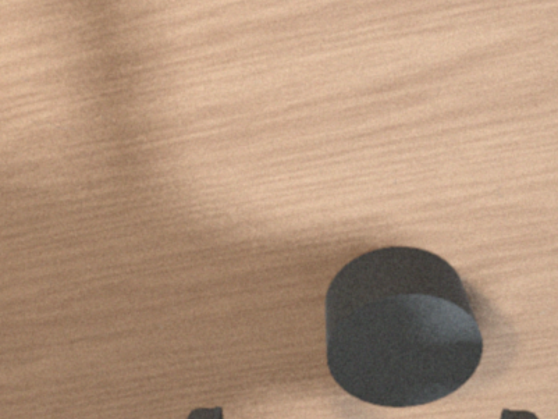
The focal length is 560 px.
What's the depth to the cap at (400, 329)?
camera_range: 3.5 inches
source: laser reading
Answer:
The depth is 3.5 inches.
